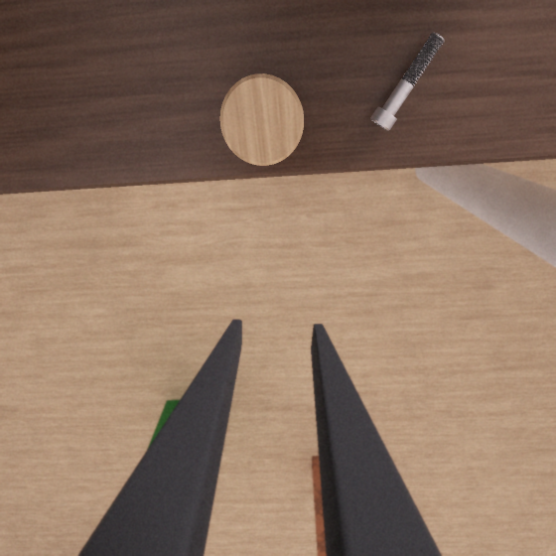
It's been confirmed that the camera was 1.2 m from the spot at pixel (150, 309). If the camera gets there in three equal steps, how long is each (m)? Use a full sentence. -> That comes to 0.4 m.
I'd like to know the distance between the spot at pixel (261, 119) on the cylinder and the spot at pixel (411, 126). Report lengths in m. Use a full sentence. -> Going straight from the spot at pixel (261, 119) on the cylinder to the spot at pixel (411, 126) covers 0.067 m.
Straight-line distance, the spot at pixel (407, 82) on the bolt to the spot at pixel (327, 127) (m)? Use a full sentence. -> Measured point to point, the spot at pixel (407, 82) on the bolt and the spot at pixel (327, 127) are 0.034 m apart.
